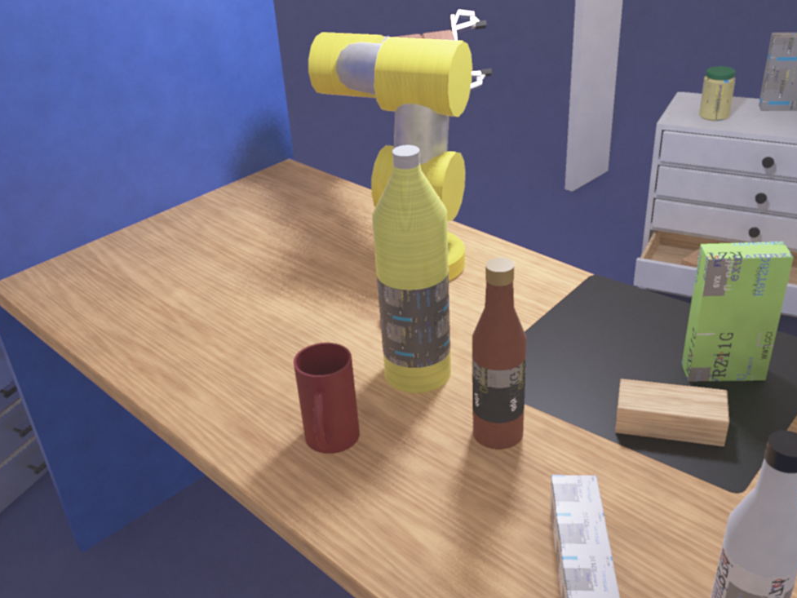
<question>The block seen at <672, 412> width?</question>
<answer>The width across the block seen at <672, 412> works out to 6.5 centimeters.</answer>
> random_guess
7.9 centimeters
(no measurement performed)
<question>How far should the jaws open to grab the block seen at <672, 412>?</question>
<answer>Measured across, the block seen at <672, 412> comes to 6.5 centimeters.</answer>
